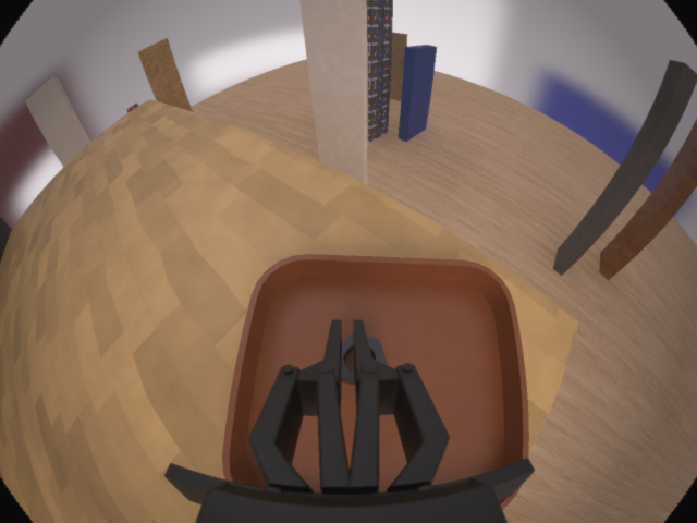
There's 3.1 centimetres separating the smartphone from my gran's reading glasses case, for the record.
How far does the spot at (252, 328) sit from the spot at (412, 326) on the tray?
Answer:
roughly 13.9 centimetres
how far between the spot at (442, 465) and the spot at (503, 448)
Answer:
5.8 centimetres or so.
